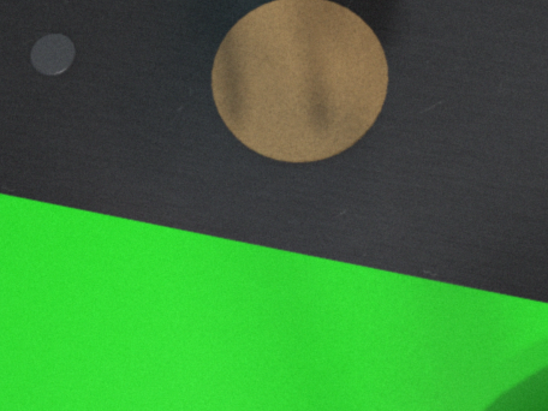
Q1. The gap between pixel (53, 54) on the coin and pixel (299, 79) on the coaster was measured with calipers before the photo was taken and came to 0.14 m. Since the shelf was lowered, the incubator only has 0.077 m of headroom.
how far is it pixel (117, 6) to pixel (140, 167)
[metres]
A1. 0.099 m.

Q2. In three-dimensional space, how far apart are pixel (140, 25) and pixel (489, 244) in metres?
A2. 0.226 m.

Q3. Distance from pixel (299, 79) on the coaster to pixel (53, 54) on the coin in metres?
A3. 0.14 m.

